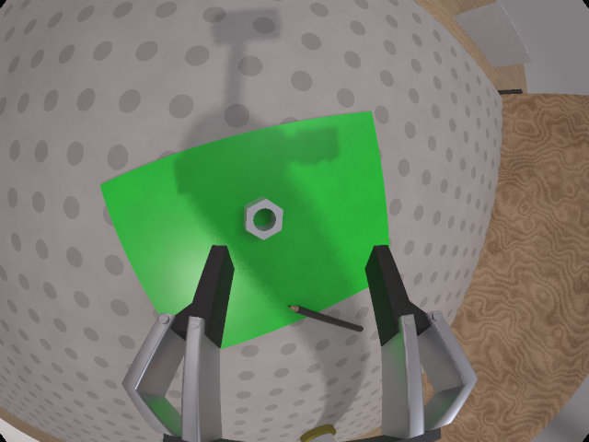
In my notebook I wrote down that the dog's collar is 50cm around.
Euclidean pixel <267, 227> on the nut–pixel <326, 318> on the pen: 14.2cm
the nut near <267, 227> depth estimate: 20.4cm
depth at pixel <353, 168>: 23.2cm
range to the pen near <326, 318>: 25.9cm
